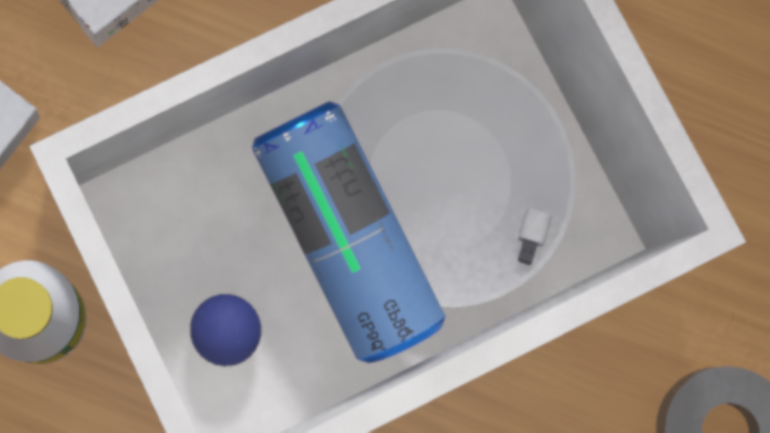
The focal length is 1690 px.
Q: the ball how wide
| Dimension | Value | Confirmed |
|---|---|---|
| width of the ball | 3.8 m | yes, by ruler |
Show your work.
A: 3.8 m can't be right, so I'll go by the picture.
Distance ≈ 92.0 cm
Edge pixels: (189, 330), (260, 330)
Span in pixels = 260 − 189 = 71 px
Physical span = distance × span in pixels ÷ focal length = 92.0 × 71 ÷ 1690 = 3.9 cm
